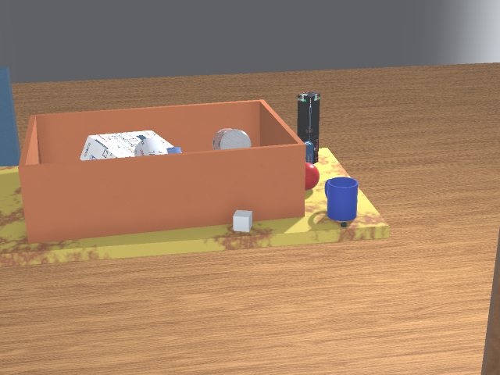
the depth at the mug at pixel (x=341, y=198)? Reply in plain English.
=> 158 cm.
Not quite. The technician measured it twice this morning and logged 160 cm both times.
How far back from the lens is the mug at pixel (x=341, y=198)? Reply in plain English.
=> Depth: 160 cm.
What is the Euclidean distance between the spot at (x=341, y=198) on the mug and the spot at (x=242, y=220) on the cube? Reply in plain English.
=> 23 cm
